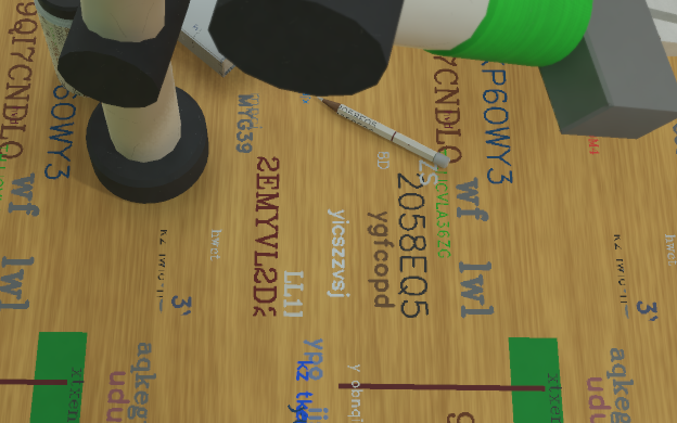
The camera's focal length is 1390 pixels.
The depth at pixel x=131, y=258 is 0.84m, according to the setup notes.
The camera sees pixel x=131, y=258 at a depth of 0.84m.
